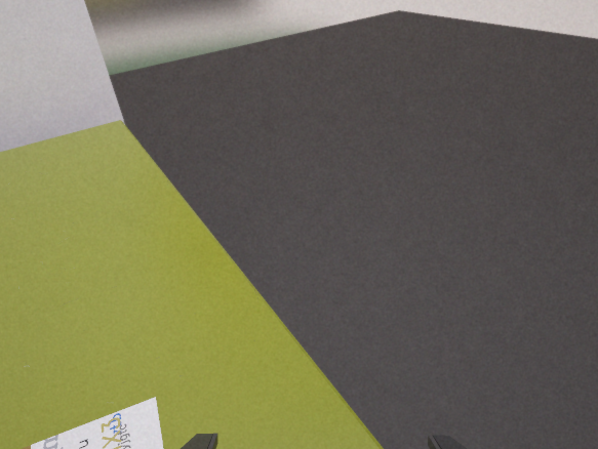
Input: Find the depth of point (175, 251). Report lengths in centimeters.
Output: 27 cm
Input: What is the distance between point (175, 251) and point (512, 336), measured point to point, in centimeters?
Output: 129 cm
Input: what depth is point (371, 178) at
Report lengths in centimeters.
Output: 211 cm
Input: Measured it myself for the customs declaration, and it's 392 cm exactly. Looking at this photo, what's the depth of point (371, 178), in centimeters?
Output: 392 cm
